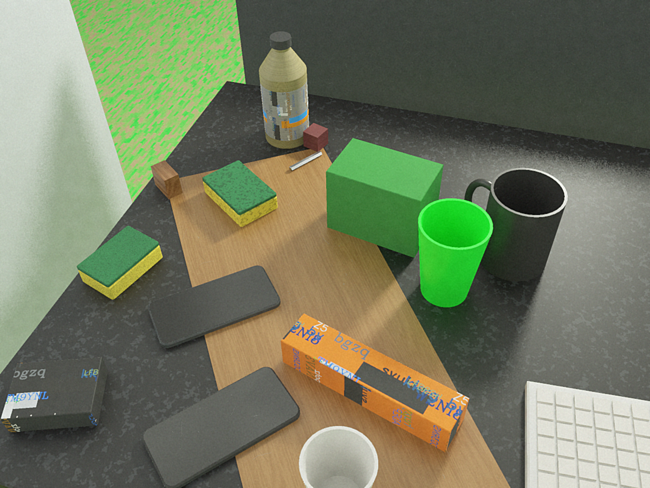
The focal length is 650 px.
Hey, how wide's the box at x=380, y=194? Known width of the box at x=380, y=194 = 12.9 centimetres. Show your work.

True size = 12.9 cm (your figure)
So the width is 12.9 cm.
